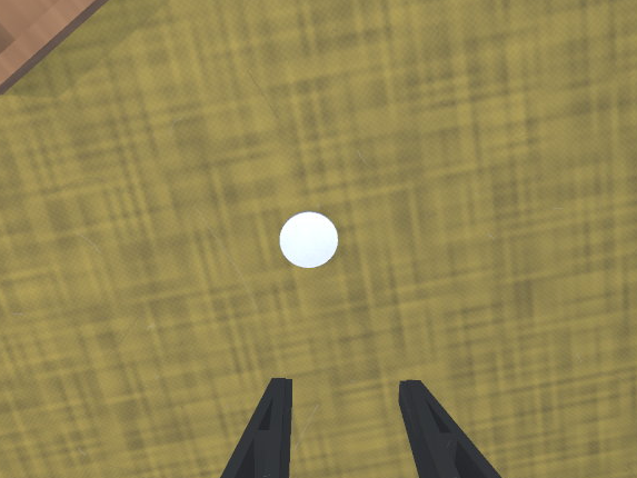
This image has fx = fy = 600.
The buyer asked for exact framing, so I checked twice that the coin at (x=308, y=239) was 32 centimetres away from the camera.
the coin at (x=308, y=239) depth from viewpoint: 32 centimetres
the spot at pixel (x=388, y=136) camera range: 31 centimetres
